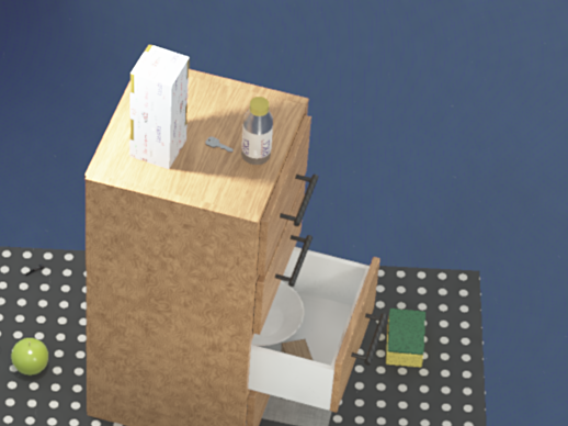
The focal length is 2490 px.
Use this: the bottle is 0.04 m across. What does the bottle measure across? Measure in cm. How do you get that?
Physical span = 4.0 cm (from the question)
There's nothing to calculate: the width is 4.0 cm.
